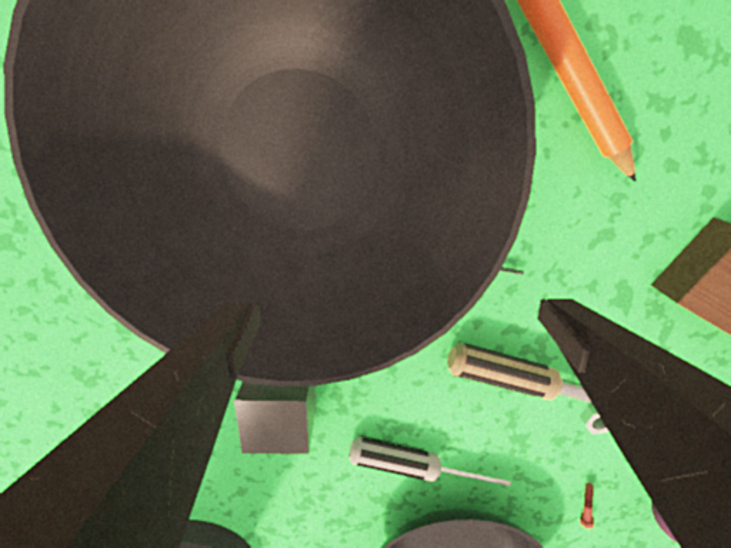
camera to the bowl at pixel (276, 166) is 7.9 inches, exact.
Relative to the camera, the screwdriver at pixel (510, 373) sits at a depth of 9.1 inches.
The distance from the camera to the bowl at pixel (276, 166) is 7.9 inches.
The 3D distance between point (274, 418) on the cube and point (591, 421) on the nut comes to 7.6 inches.
